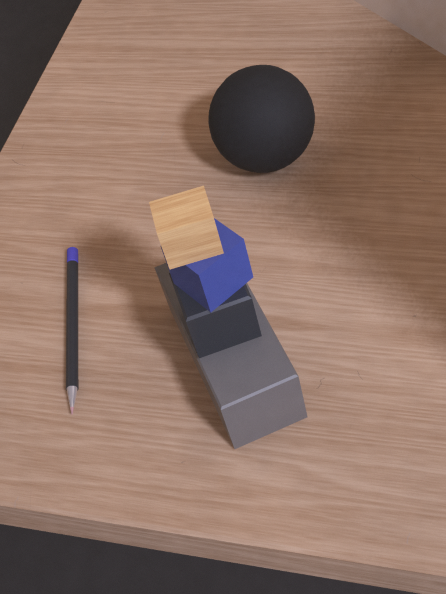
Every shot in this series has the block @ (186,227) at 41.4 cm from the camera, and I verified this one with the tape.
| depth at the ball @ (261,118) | 55.7 cm |
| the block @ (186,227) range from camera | 41.4 cm |
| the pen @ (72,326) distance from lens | 54.8 cm |
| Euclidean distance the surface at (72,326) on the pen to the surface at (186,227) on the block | 15.9 cm |
